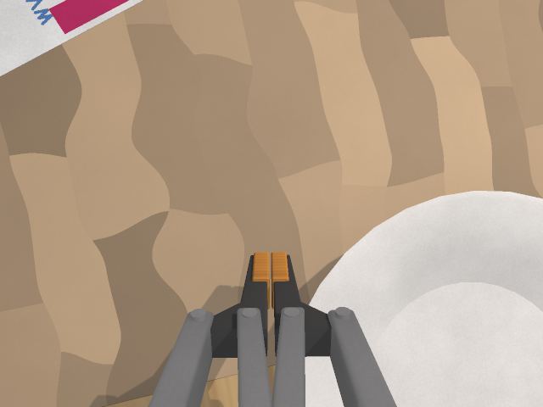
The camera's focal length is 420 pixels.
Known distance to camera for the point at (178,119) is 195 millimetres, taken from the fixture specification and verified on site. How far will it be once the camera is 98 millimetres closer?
97 millimetres.

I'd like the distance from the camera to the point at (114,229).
186 millimetres.

